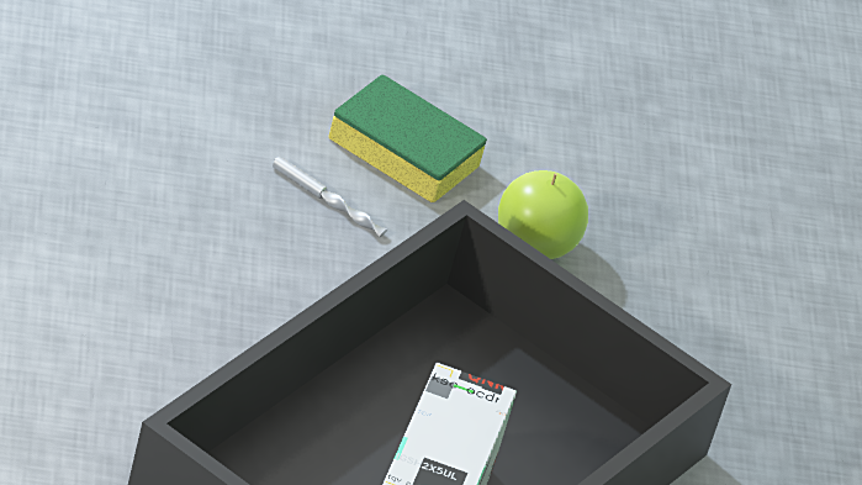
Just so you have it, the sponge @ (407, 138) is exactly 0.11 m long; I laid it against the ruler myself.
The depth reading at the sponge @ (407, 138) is 3.61 m.
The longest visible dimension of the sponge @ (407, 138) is 0.11 m.
